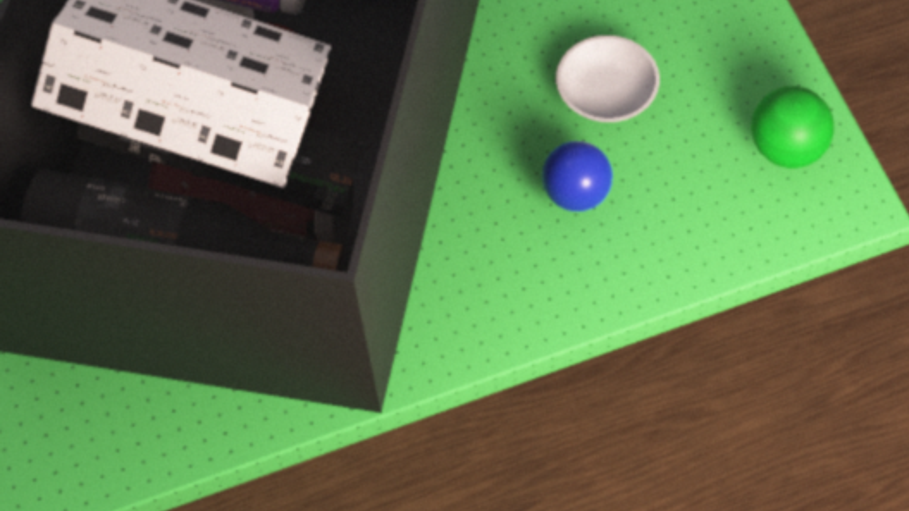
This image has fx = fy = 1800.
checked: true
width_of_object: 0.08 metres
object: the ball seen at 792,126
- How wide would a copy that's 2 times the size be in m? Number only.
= 0.16
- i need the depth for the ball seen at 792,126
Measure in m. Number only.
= 1.78
